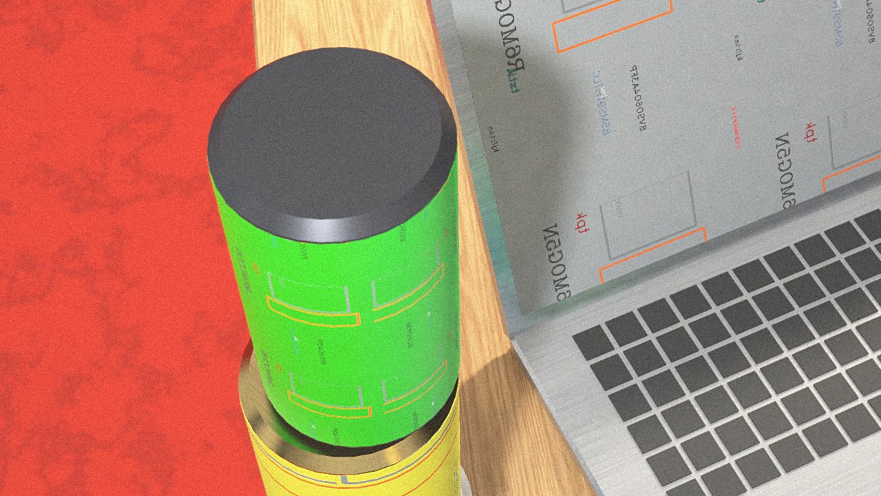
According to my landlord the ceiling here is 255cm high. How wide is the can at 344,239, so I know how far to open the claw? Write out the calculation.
Distance ≈ 38.0 cm
Edge pixels: (229, 250), (458, 244)
Size in the image = √((458 − 229)² + (250 − 244)²) = 229 px
Focal length ≈ 1380 px
Physical size = distance × size in the image ÷ focal length = 38.0 × 229 ÷ 1380 = 6.3 cm
